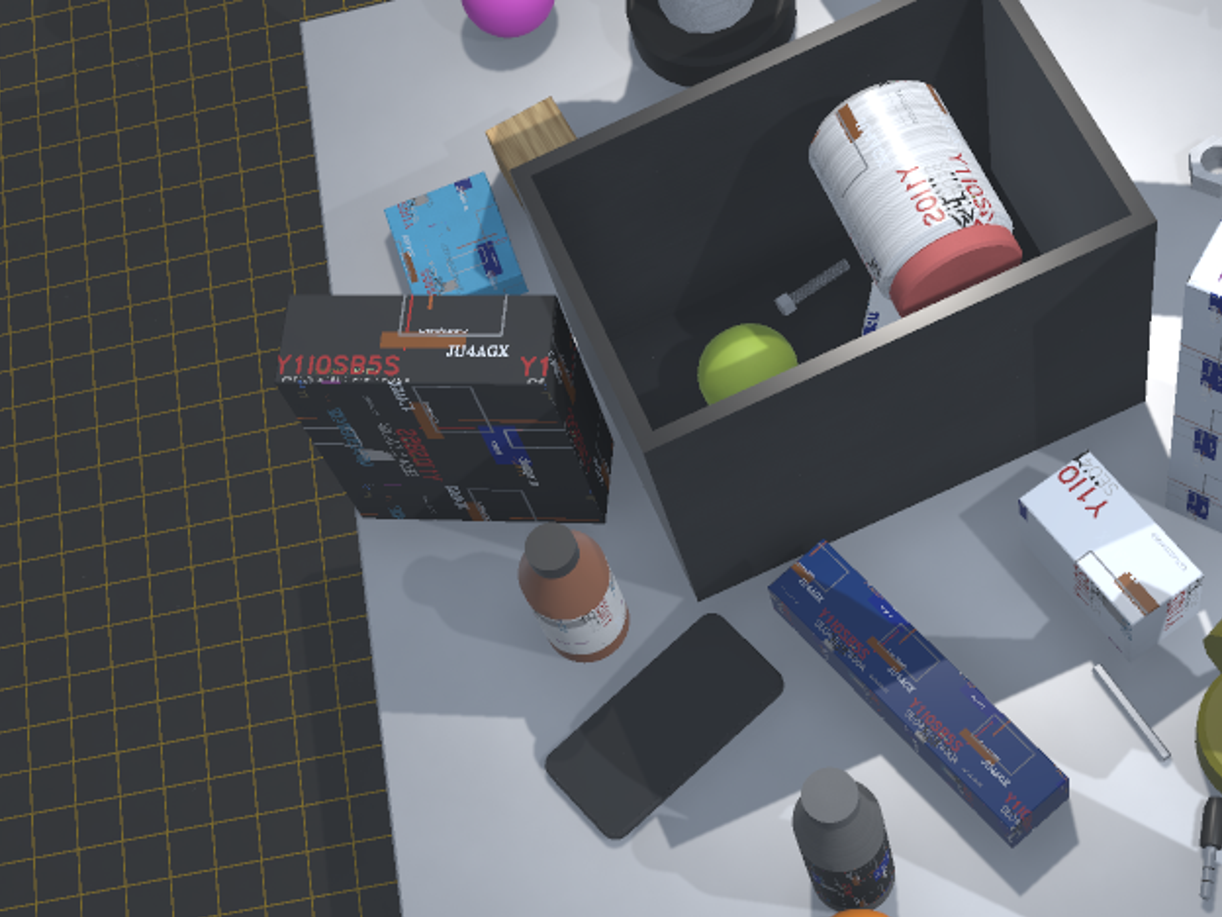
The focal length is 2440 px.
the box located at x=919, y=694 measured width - 0.05 m
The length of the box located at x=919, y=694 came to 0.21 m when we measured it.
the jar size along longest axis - 0.13 m
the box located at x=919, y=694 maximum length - 0.21 m
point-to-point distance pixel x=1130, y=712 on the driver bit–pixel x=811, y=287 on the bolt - 0.35 m
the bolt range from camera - 1.59 m
